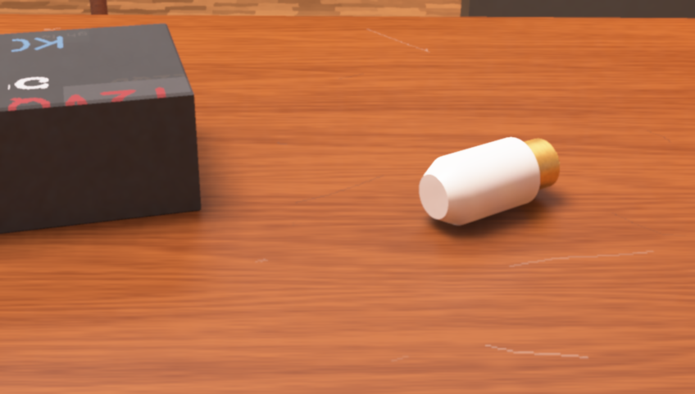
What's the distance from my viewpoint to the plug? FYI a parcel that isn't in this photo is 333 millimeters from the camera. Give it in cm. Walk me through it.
Real size ≈ 2.1 cm
Edge pixels: (478, 146), (500, 211)
Size in pixels = √((500 - 478)² + (211 - 146)²) = 69 px
Focal length ≈ 950 px
Distance = focal length × real size / size in pixels = 950 × 2.1 / 69 = 28.9 cm
